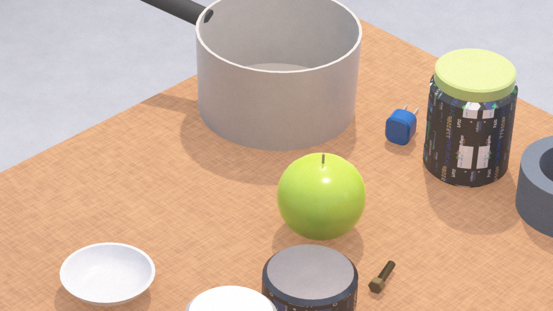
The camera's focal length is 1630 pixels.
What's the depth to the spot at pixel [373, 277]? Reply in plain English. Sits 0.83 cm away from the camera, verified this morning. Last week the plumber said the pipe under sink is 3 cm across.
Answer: That 0.83 cm doesn't fit this picture. I'd estimate 149 cm.
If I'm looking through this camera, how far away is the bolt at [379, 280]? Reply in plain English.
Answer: That's 147 cm.
